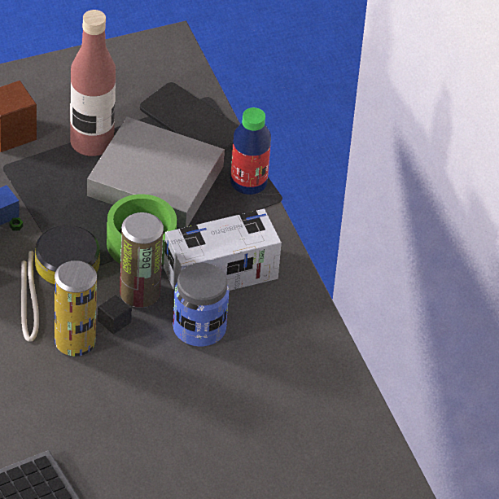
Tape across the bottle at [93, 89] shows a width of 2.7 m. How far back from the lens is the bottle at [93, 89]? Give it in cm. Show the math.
2.7 m can't be right, so I'll go by the picture.
Real size ≈ 5.9 cm
Opposite edges: (71, 82), (114, 83)
Apparent size = √((114 - 71)² + (83 - 82)²) = 43 px
Focal length ≈ 2870 px
Depth = focal length · real size / apparent size = 2870 · 5.9 / 43 = 393.8 cm
